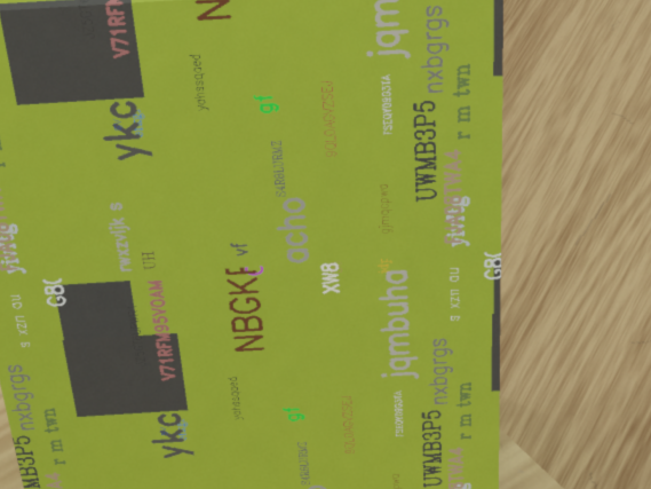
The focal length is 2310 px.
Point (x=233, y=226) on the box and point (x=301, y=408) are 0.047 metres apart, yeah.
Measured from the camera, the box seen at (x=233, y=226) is 0.378 metres away.
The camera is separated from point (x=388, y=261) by 0.385 metres.
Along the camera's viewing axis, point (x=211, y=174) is 0.37 metres out.
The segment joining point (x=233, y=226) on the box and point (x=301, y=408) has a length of 0.047 metres.
